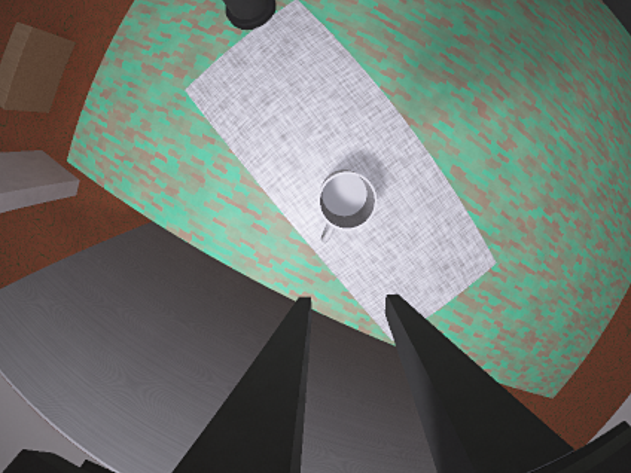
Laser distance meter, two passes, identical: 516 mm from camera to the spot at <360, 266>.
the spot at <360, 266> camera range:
516 mm
